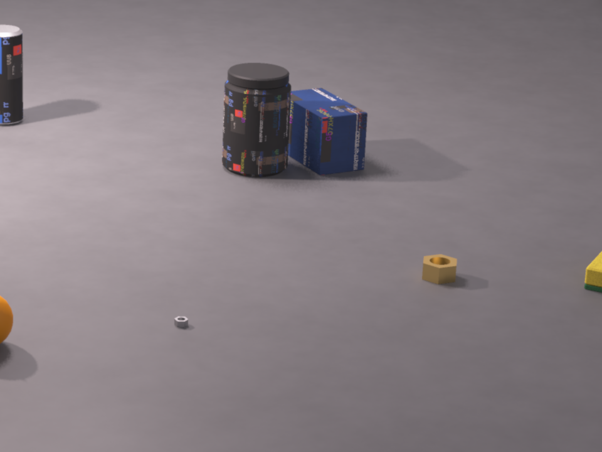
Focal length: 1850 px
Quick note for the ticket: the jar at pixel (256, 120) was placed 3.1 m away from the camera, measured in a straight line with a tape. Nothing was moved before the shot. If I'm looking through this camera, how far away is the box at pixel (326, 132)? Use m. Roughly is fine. approx. 3.1 m
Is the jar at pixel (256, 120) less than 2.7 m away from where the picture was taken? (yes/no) no
